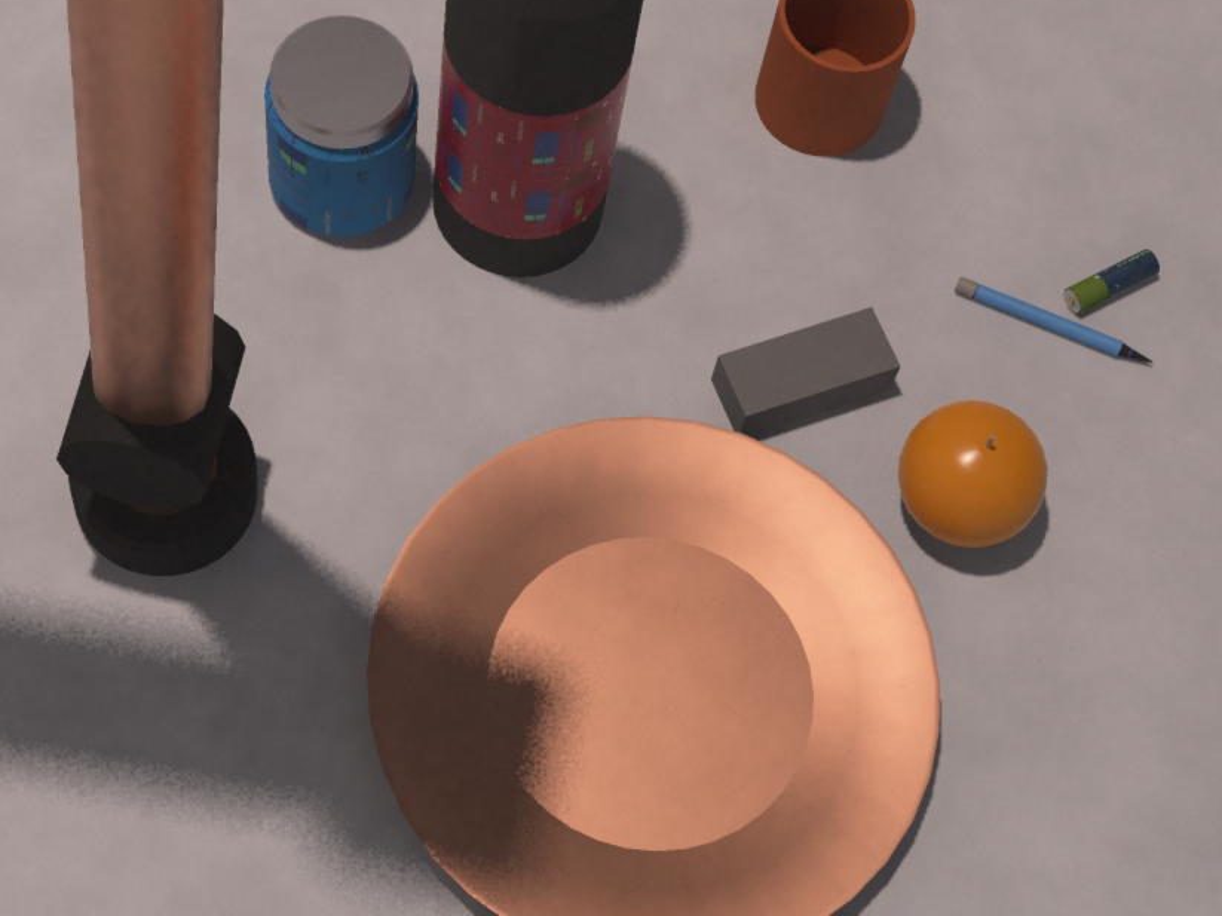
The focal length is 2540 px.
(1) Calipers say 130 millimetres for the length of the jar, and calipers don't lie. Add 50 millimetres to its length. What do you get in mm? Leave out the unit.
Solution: 180
